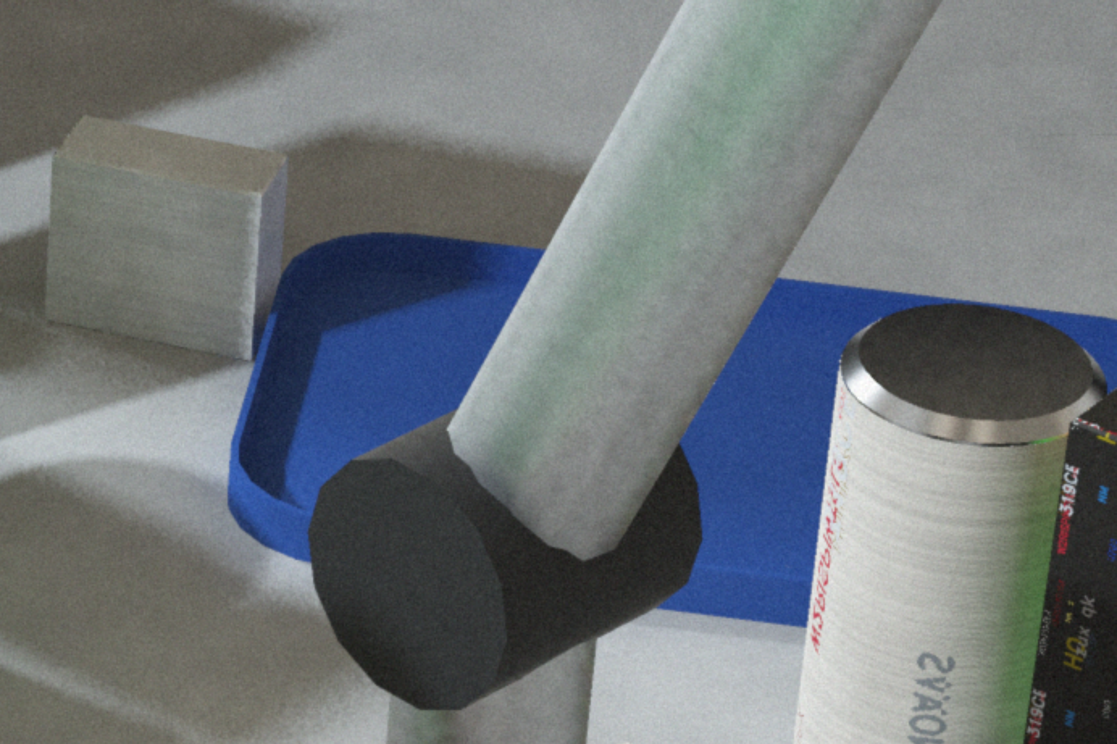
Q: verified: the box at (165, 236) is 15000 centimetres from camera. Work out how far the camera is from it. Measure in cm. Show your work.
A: 15000 centimetres can't be right, so I'll go by the picture.
Physical size ≈ 6.6 cm
Edges: (50, 216), (280, 260)
Size in pixels = √((280 − 50)² + (260 − 216)²) = 234 px
Focal length ≈ 6430 px
Distance = focal length × physical size / size in pixels = 6430 × 6.6 / 234 = 181.4 cm
